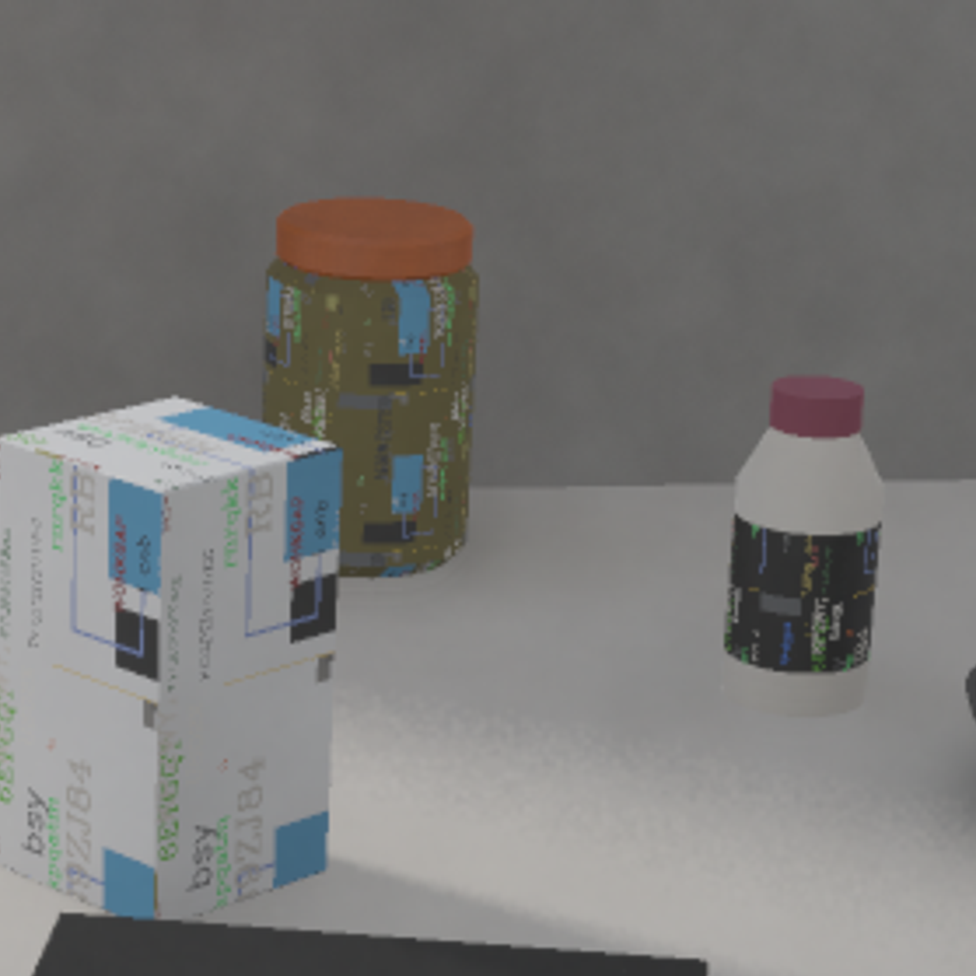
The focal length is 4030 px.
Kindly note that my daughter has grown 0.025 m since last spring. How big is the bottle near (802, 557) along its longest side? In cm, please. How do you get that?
Distance ≈ 131.0 cm
Opposite edges: (791, 716), (819, 374)
Size in the image = sqrt((819 - 791)^2 + (716 - 374)^2) = 343 px
True size = distance * size in the image / focal length = 131.0 * 343 / 4030 = 11.1 cm
